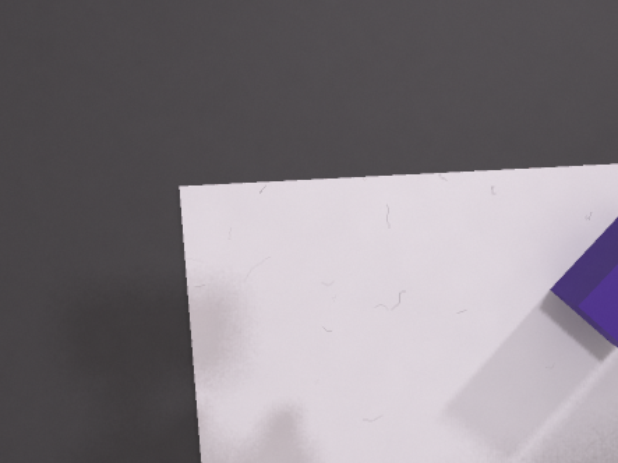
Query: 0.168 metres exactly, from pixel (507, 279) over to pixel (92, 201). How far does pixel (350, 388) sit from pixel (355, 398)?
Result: 0.005 metres.
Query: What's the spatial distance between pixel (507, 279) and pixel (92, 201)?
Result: 0.168 metres.
